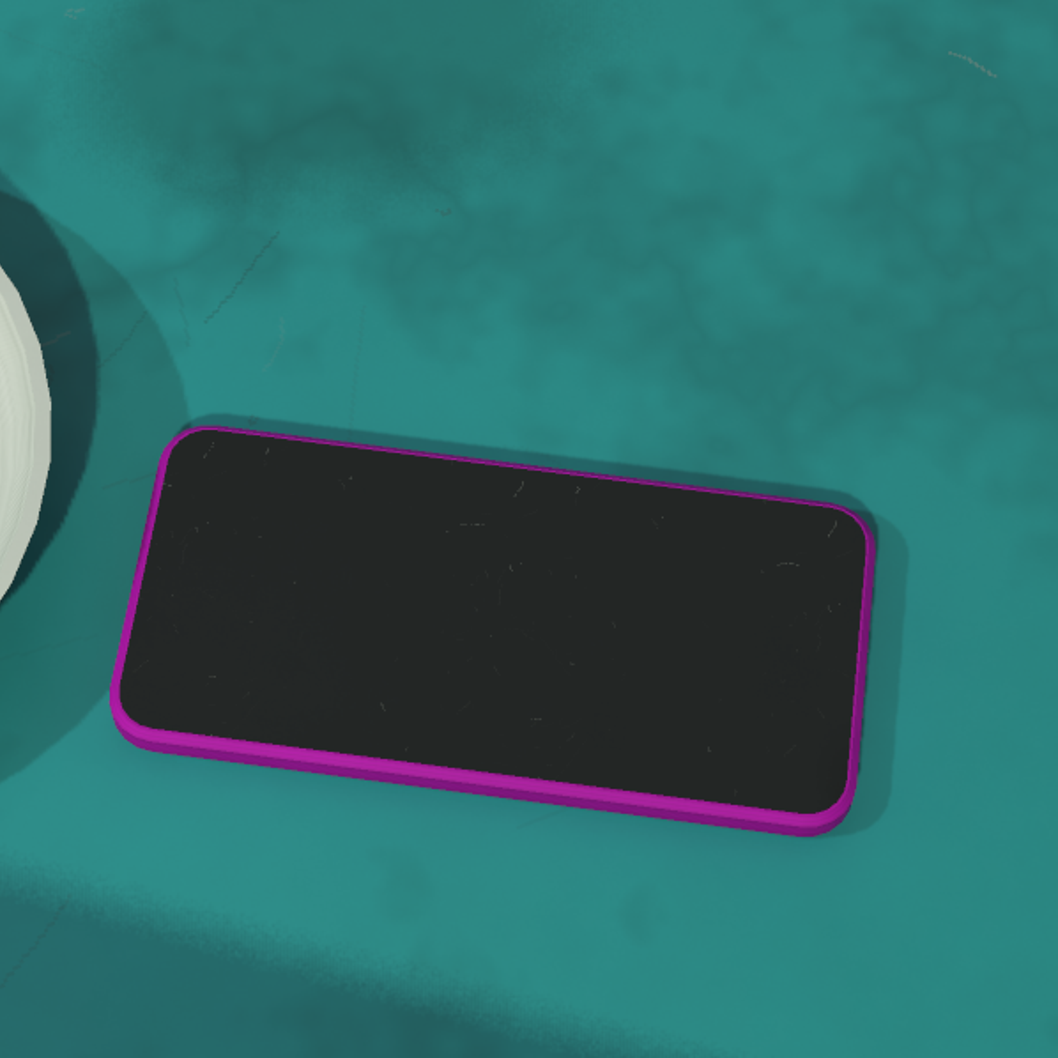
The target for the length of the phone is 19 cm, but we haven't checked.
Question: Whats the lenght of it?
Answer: It's about 14.2 cm long.

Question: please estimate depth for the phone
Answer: It's 58.1 cm away.

